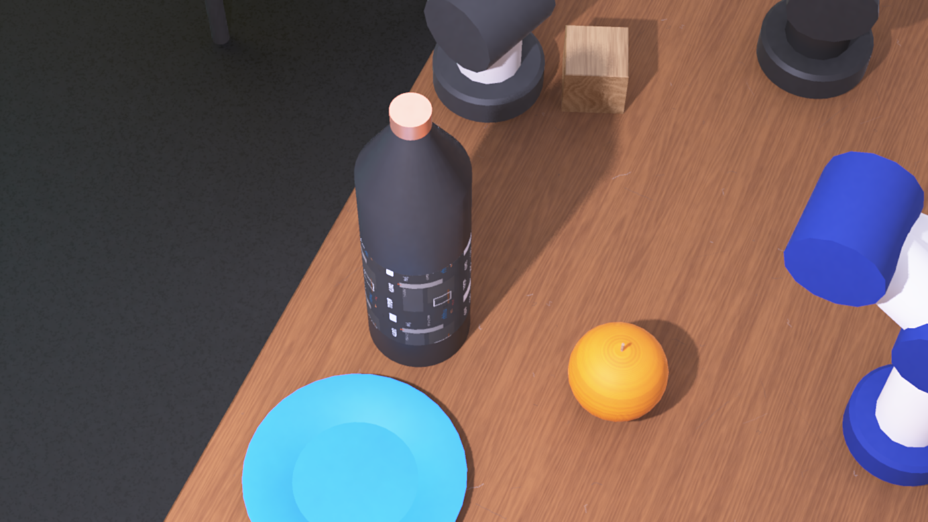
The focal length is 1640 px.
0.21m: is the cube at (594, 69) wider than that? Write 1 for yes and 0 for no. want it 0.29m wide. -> 0
